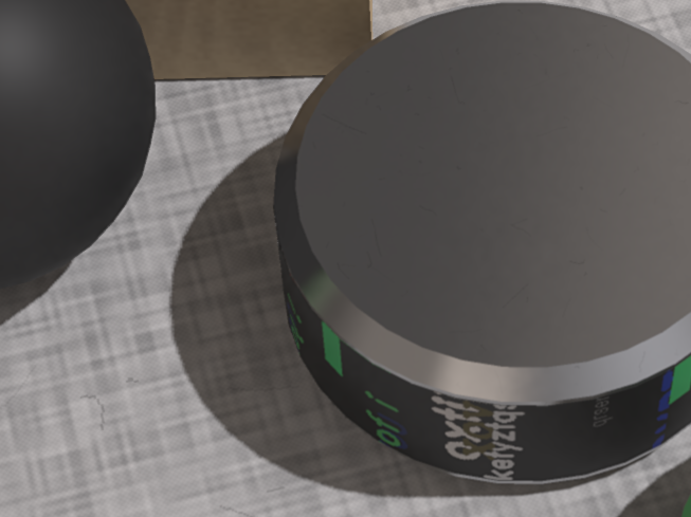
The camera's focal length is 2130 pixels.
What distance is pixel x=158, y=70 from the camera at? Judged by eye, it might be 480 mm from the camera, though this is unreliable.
416 mm

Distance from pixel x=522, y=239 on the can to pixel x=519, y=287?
10 mm

